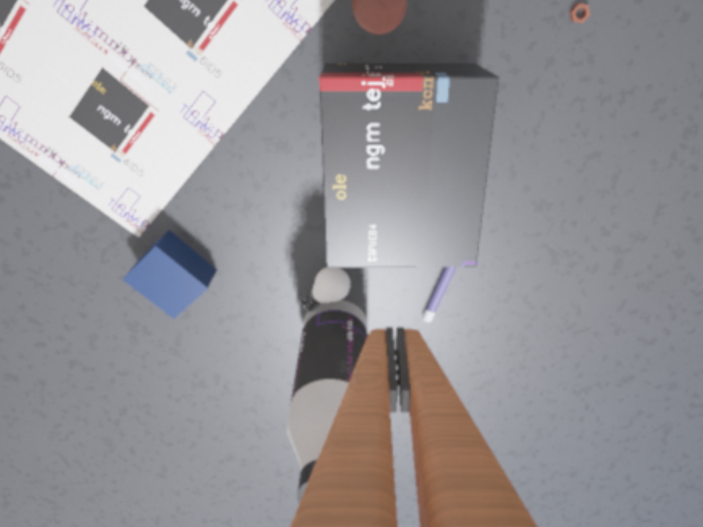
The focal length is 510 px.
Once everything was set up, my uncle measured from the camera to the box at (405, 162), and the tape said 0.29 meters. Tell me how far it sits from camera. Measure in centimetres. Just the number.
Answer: 29
